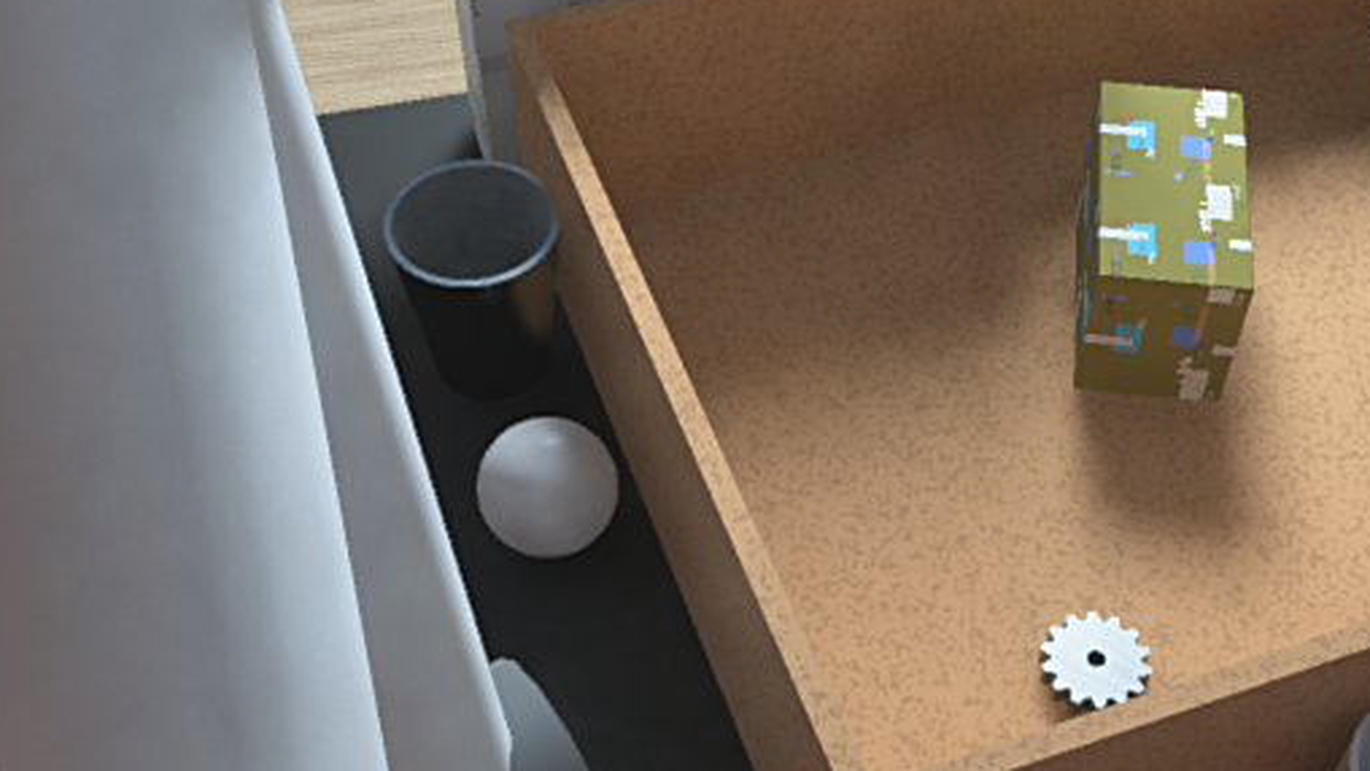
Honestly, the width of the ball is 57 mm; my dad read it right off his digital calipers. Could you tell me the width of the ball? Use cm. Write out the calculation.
True span ≈ 5.7 cm (from the question)
No estimate is needed, so the answer is 5.7 cm.
